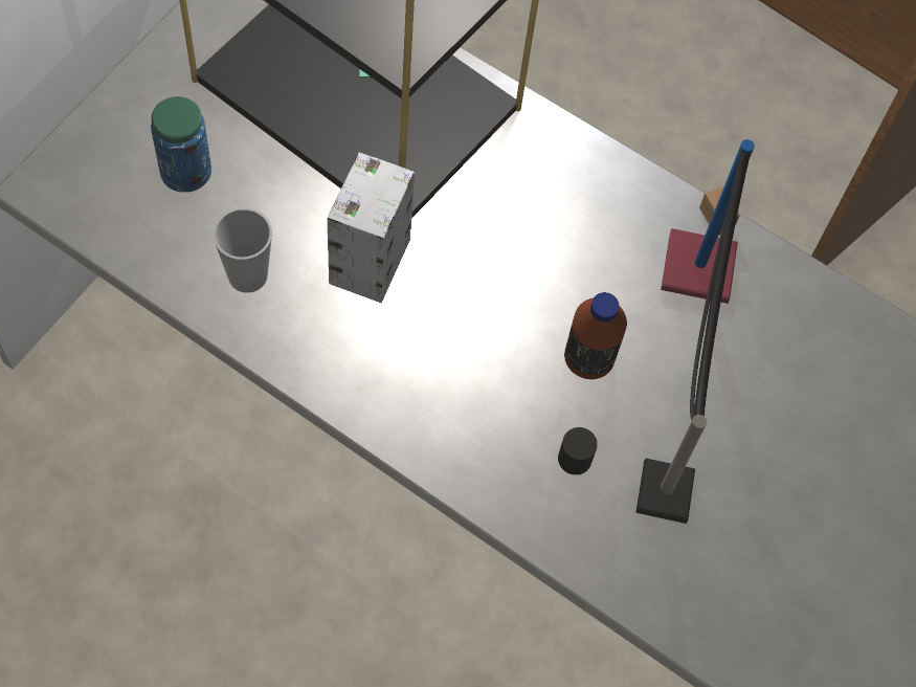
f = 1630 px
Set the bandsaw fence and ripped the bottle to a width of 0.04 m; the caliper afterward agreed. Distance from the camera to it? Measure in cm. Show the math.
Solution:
True size ≈ 4.0 cm, as given
Edges: (571, 327), (620, 343)
Size in pixels = √((620 − 571)² + (343 − 327)²) = 52 px
Distance from the camera = focal length × true size ÷ size in pixels = 1630 × 4.0 ÷ 52 = 125.4 cm
